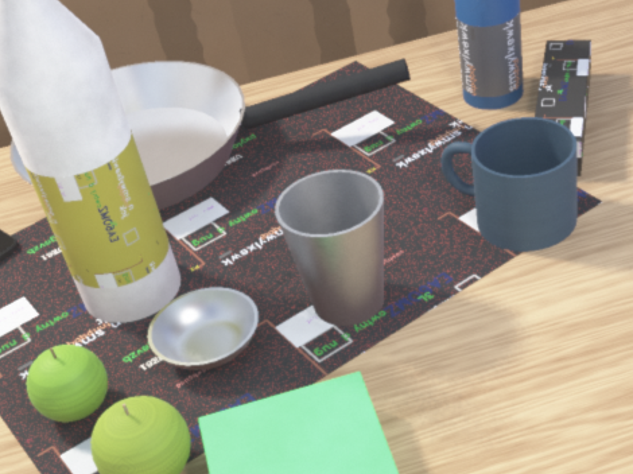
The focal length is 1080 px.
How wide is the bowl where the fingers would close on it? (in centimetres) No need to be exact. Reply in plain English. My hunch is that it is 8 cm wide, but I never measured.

Around 9 cm, I'd say.

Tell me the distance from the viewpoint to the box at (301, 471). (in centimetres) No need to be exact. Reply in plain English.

About 74 cm.

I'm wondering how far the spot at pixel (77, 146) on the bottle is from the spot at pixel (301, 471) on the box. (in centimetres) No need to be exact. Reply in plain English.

They're about 30 cm apart.

